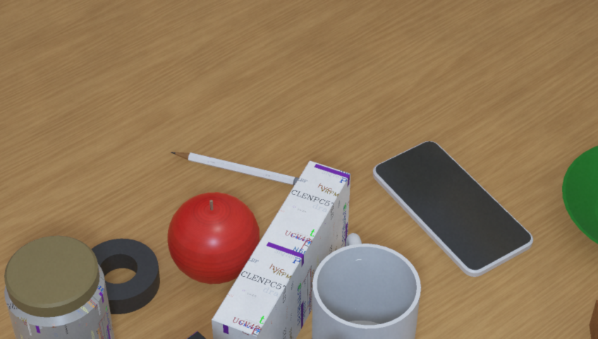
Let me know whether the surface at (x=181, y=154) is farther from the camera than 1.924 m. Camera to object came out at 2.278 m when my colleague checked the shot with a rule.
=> Yes.
